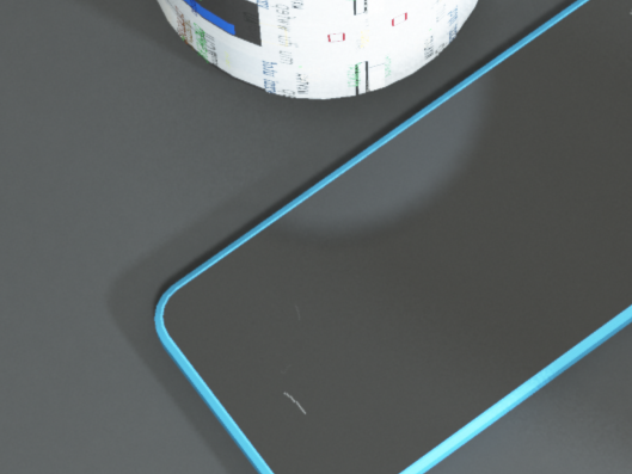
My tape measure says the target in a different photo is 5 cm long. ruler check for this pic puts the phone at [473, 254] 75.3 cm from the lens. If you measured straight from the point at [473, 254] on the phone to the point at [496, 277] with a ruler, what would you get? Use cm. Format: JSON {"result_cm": 0.6}
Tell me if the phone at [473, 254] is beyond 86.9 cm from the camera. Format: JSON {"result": false}
